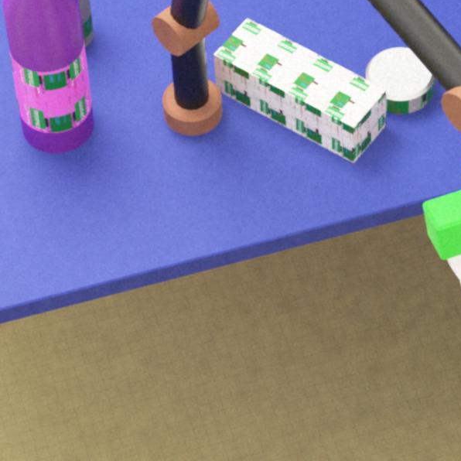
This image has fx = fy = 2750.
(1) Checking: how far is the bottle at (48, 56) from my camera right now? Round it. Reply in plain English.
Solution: 320 cm, roughly.
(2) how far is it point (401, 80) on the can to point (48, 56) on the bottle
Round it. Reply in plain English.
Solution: My estimate is 45 cm.
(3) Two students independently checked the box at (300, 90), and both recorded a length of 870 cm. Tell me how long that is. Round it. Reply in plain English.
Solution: 870 cm can't be right. It looks like about 22 cm.
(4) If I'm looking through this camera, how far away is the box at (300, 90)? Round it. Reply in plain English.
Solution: The camera is 331 cm from the box at (300, 90).
